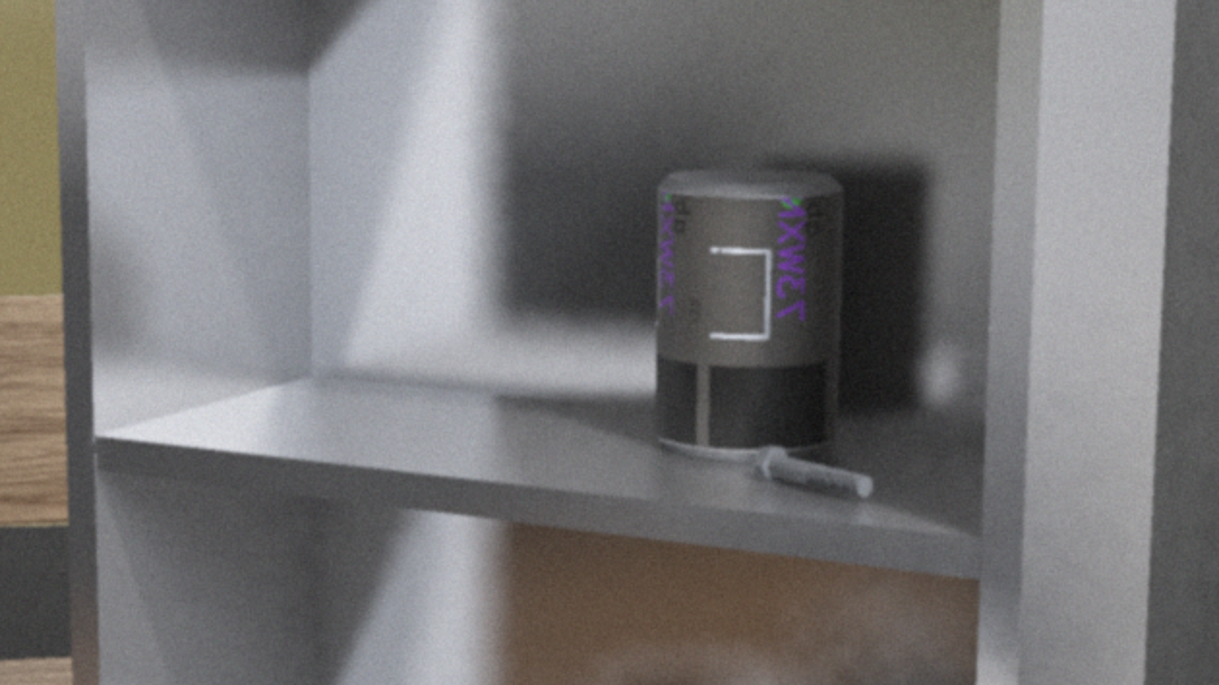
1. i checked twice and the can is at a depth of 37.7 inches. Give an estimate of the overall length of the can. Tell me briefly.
4.2 inches.
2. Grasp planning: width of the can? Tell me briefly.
2.6 inches wide.
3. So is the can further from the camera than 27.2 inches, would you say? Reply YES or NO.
YES
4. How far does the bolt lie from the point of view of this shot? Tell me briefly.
It's 36.5 inches away.
